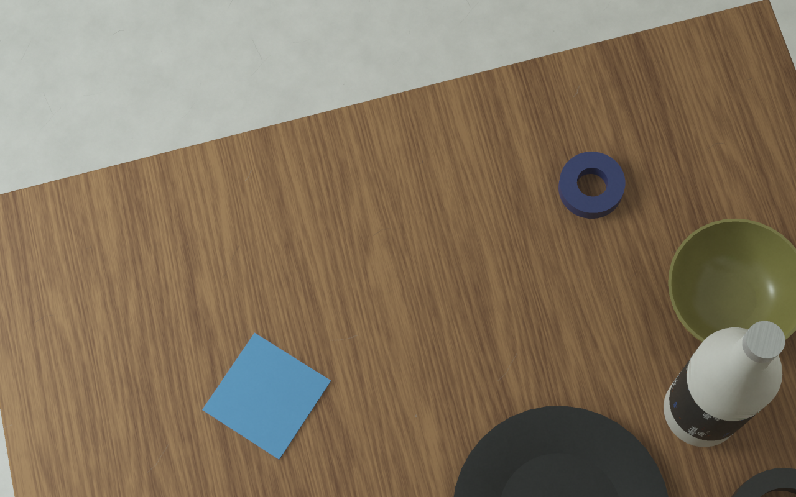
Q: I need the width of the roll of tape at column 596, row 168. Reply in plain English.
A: Roughly 68 millimeters.
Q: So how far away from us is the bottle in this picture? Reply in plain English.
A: It's 1123 millimeters away.
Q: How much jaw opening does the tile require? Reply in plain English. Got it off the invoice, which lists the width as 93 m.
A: I think there's been a mix-up: it looks like 93 millimeters, not 93 m.
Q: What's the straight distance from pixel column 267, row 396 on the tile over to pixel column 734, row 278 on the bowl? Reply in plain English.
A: The distance is about 490 millimeters.
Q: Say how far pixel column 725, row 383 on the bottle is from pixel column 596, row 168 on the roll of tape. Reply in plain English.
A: I'd say 342 millimeters.
